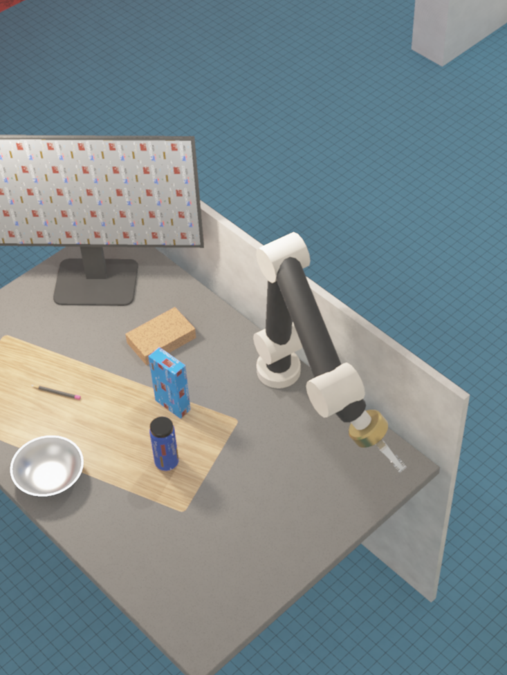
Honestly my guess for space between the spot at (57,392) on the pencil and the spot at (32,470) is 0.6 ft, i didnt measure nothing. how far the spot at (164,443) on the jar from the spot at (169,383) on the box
The straight-line distance between the spot at (164,443) on the jar and the spot at (169,383) on the box is 0.6 ft.
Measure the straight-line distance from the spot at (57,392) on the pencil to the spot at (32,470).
A string stretched from the spot at (57,392) on the pencil to the spot at (32,470) would measure 0.8 ft.
